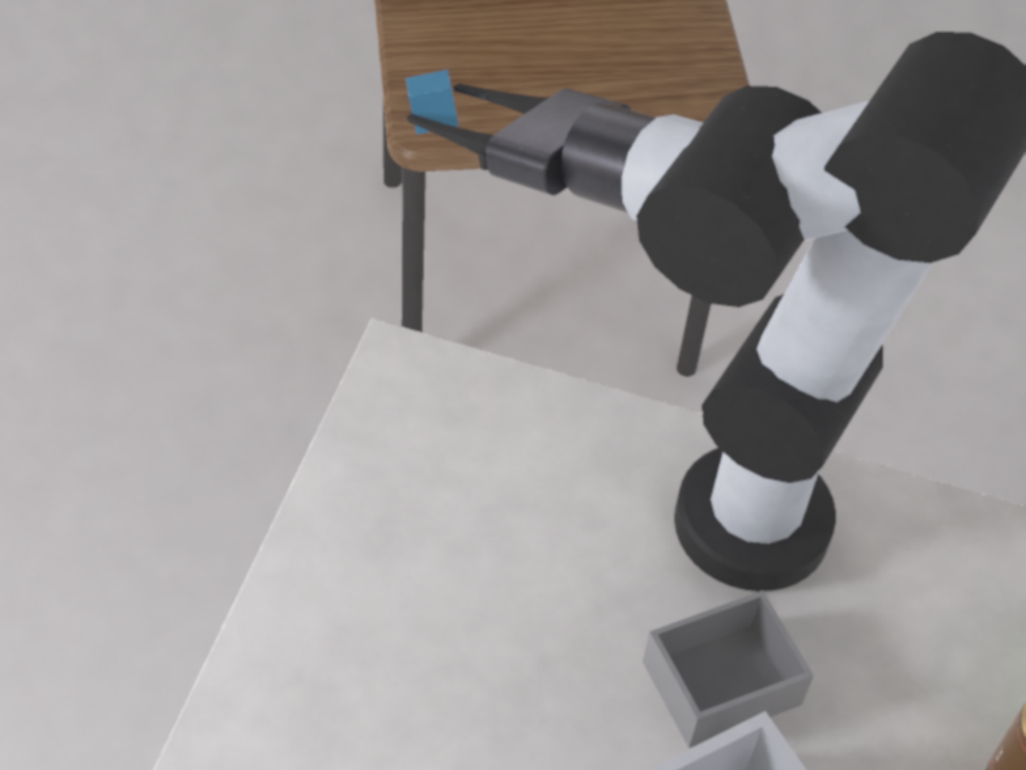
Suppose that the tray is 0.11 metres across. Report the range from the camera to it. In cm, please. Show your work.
Real size = 11.0 cm (given)
Endpoints: (660, 693), (793, 642)
Size in the image = sqrt((793 - 660)^2 + (693 - 642)^2) = 142 px
Focal length: about 1770 px
Depth = focal length * real size / size in the image = 1770 * 11.0 / 142 = 137.1 cm
